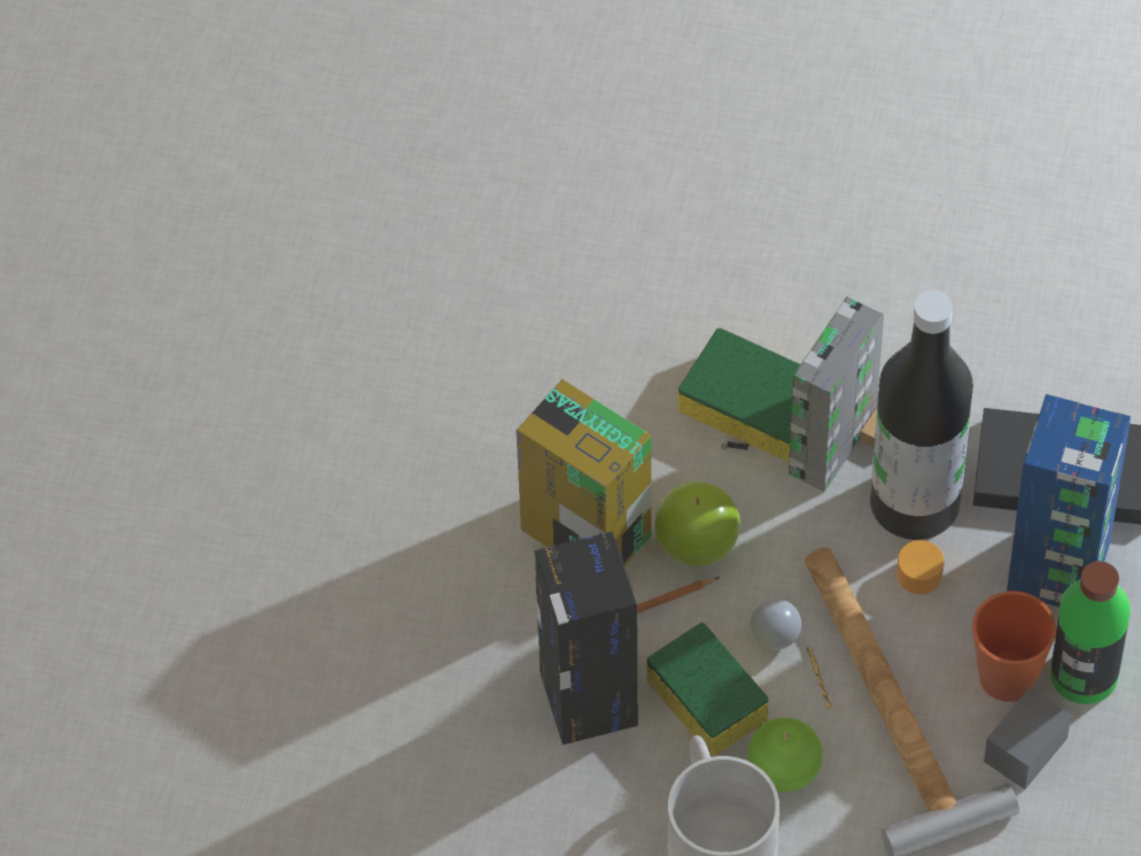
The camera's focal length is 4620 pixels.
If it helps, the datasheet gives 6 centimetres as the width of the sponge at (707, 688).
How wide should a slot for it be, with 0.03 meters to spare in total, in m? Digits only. 0.09
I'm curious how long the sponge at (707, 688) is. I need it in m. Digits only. 0.09
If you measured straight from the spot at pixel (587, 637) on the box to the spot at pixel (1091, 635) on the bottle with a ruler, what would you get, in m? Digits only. 0.37
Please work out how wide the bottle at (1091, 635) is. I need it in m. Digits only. 0.05
